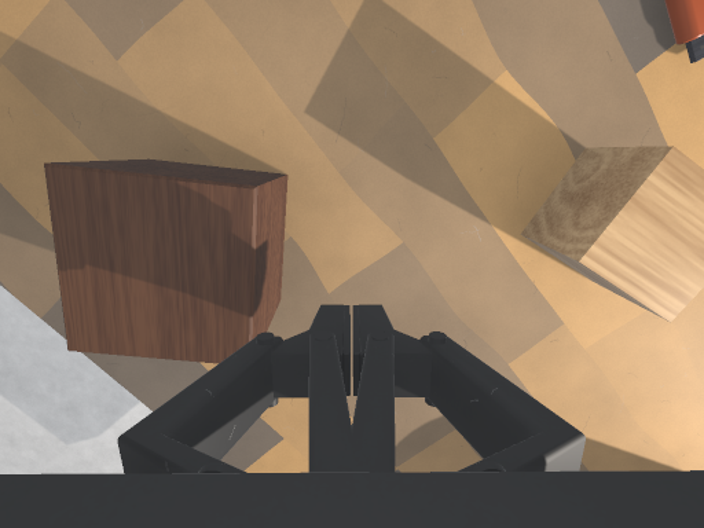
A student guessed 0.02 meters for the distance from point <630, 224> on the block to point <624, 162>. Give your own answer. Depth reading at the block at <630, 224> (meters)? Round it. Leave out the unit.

0.13

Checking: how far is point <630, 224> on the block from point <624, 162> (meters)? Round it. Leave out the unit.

0.03

